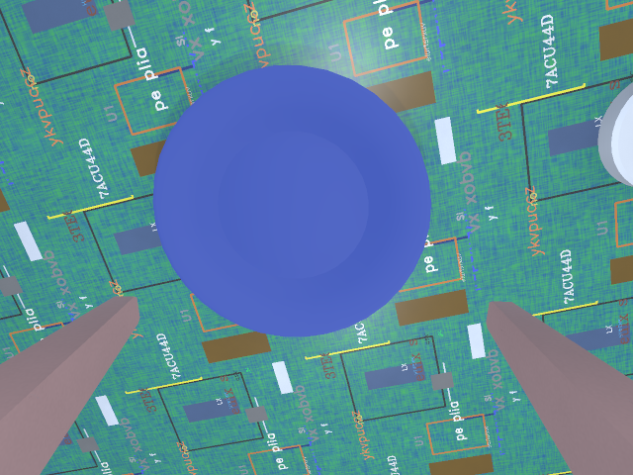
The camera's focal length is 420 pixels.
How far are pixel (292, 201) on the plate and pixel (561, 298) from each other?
0.253 meters
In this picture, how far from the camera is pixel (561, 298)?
0.376 meters
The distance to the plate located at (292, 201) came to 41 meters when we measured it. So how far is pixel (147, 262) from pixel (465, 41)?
0.32 meters
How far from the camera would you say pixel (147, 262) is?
0.381 meters
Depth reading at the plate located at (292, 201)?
I think there's been a mix-up: it looks like 0.355 meters, not 41 meters.
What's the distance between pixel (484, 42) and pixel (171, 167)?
0.257 meters
